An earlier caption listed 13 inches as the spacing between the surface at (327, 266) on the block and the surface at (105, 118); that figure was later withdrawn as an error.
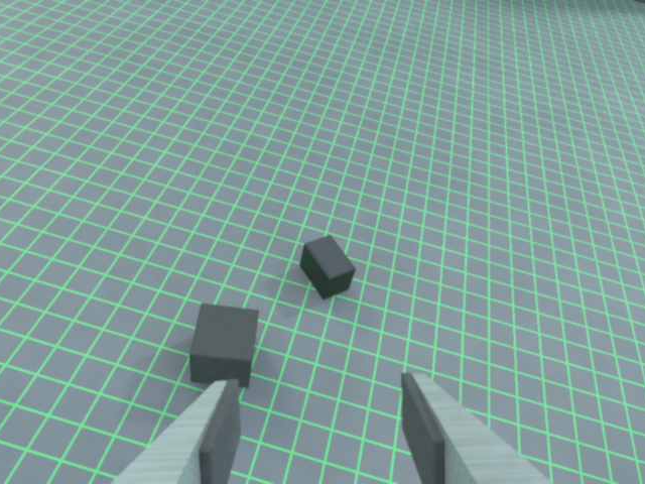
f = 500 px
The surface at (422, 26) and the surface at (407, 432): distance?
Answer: 21.4 inches
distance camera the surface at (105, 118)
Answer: 14.5 inches
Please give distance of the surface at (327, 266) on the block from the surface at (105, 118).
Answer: 8.4 inches
